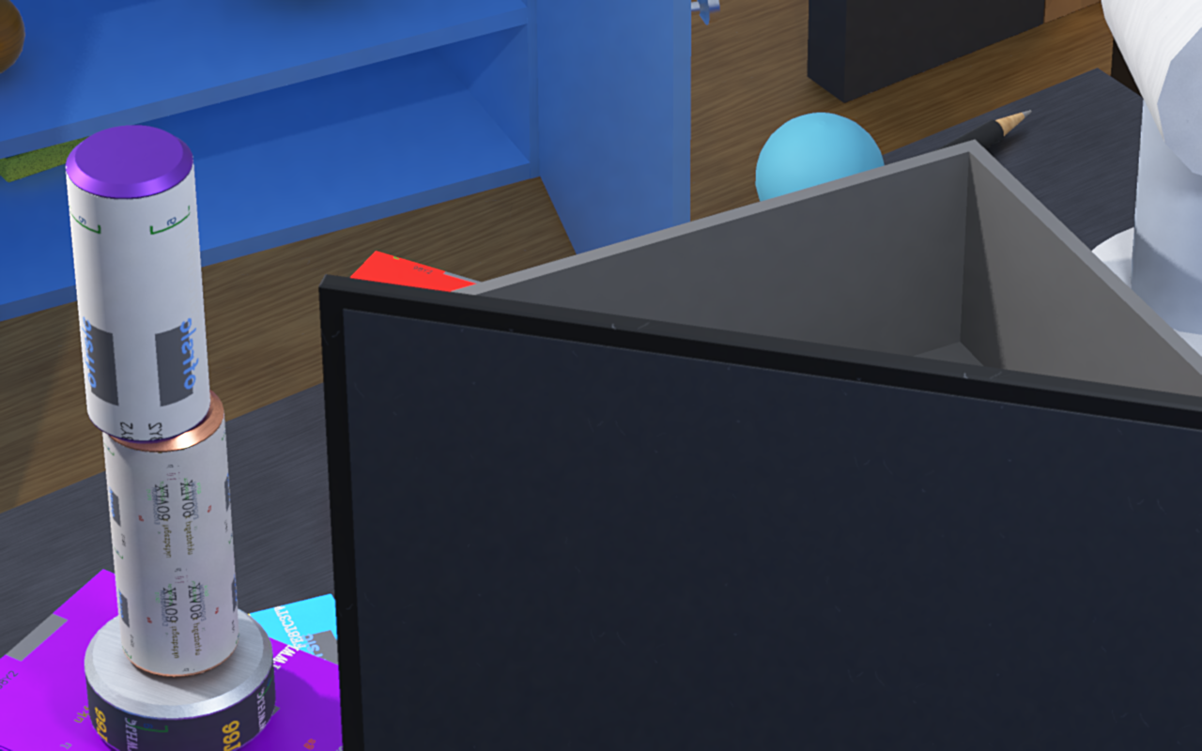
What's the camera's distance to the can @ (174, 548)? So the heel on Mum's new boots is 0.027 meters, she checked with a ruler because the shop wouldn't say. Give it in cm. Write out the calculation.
True size ≈ 5.2 cm
Edges: (113, 540), (231, 530)
Size in pixels = √((231 − 113)² + (540 − 530)²) = 118 px
Focal length ≈ 4610 px
Distance = focal length × true size / size in pixels = 4610 × 5.2 / 118 = 203.2 cm
